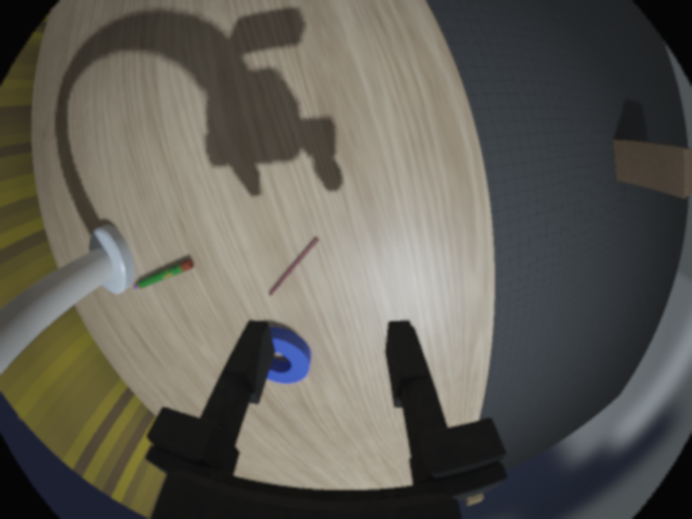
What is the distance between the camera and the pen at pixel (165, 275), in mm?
207

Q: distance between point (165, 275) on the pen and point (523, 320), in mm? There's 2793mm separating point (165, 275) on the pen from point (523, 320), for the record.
2793

